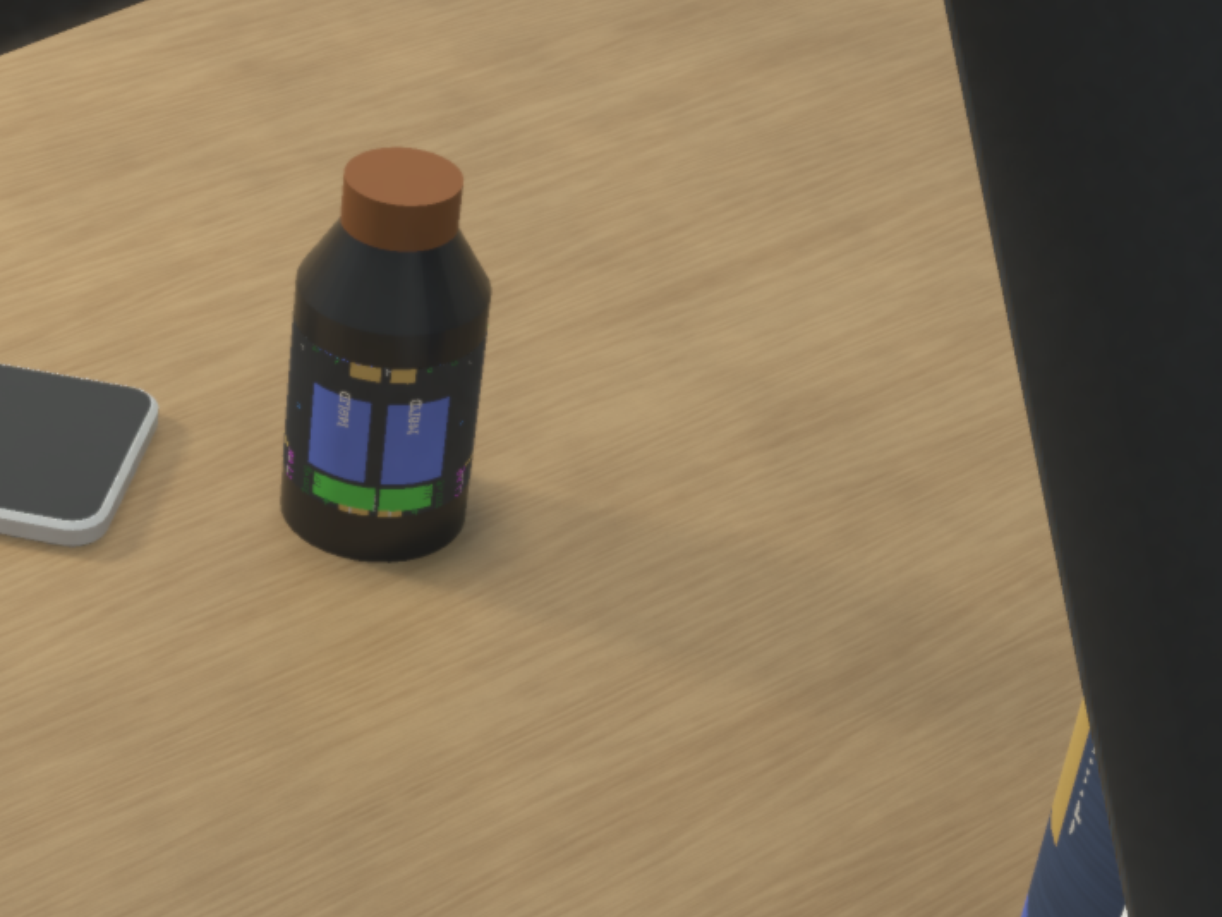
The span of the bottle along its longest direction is 109 mm.
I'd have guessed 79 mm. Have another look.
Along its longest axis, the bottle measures 109 mm.
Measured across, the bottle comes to 49 mm.
